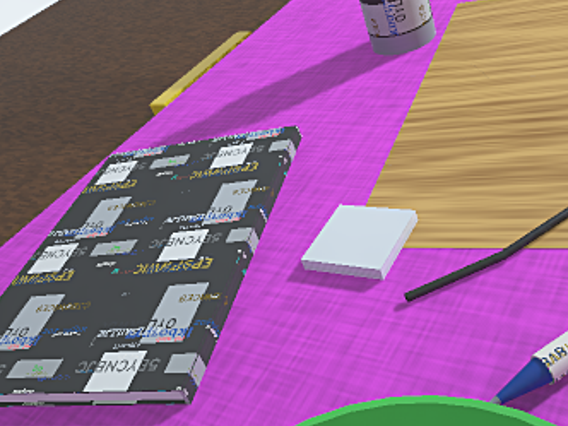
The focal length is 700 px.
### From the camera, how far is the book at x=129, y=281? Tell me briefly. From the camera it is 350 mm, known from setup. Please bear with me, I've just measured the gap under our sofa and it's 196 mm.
According to the information above, 350 mm.

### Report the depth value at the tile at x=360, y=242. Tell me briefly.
It's 320 mm away.

